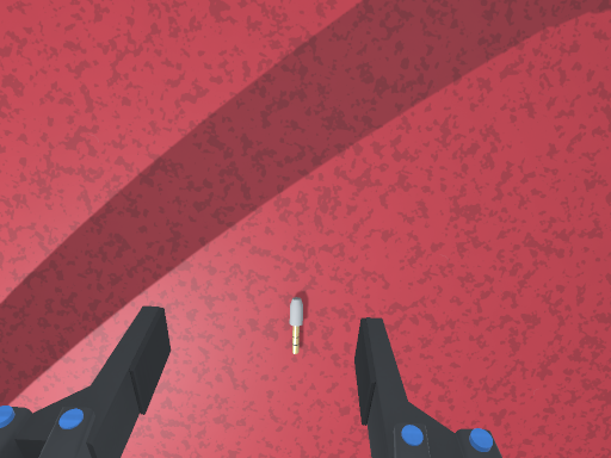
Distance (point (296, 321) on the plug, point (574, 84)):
32.7 centimetres
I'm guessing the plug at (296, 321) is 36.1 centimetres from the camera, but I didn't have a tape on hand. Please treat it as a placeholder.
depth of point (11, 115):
35.6 centimetres
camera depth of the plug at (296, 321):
37.3 centimetres
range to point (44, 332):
38.9 centimetres
